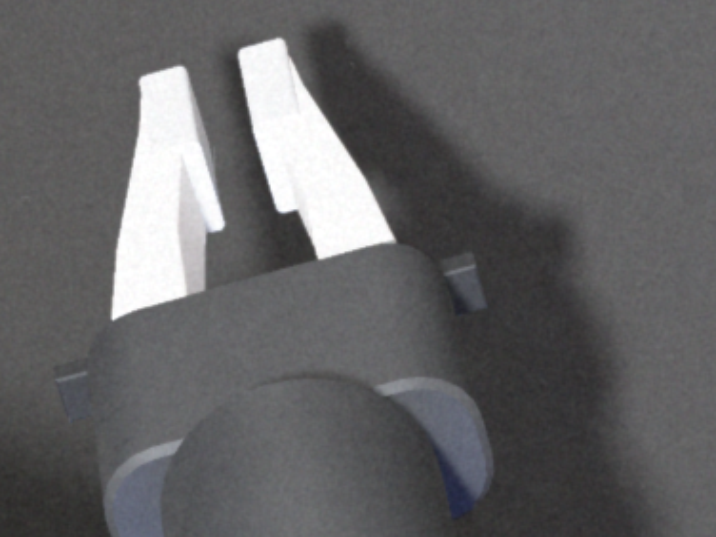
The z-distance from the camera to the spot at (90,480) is 1169 millimetres.
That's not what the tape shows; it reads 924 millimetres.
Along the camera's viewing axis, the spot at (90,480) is 924 millimetres out.
